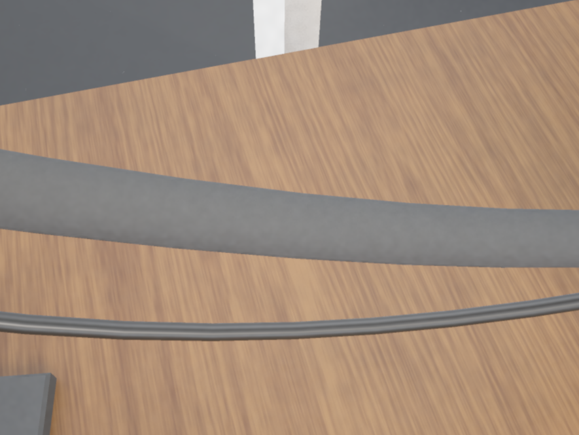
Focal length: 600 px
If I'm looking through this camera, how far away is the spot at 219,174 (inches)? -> ~17.7 inches
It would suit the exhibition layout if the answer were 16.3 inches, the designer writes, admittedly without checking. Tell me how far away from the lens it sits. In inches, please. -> ~17.7 inches
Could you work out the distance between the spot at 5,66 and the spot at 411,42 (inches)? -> ~53.1 inches
